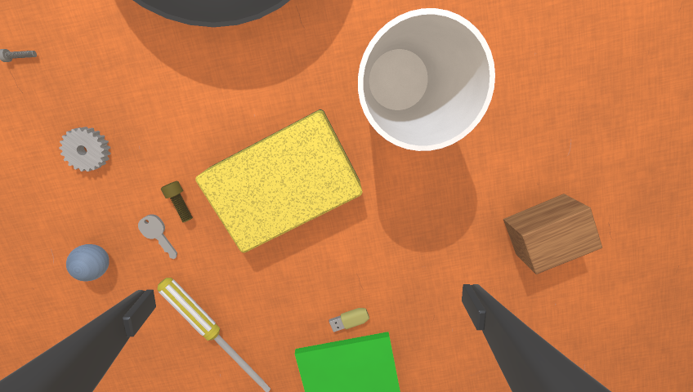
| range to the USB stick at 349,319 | 38.8 cm |
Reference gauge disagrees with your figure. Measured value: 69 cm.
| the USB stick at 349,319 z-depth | 69 cm |
